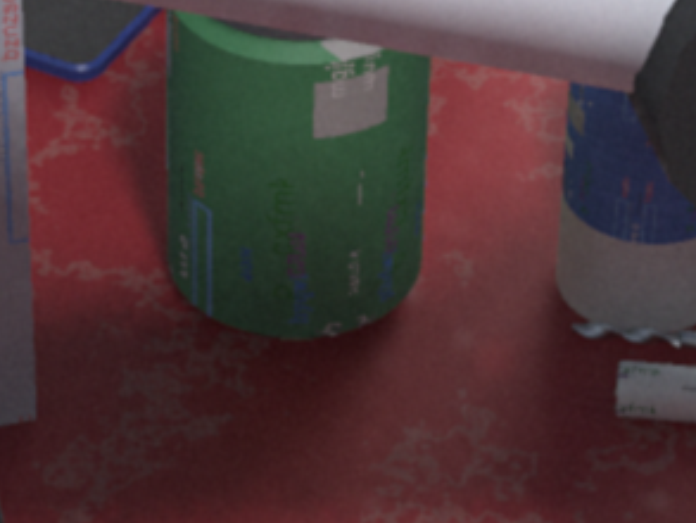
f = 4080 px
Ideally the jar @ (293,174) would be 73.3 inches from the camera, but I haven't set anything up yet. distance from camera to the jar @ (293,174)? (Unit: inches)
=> 52.8 inches
